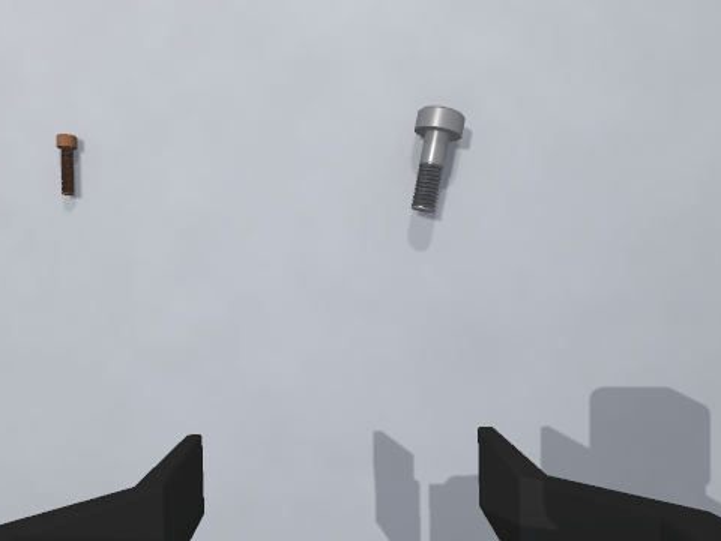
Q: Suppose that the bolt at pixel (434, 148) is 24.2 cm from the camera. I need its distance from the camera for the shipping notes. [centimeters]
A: 24.2
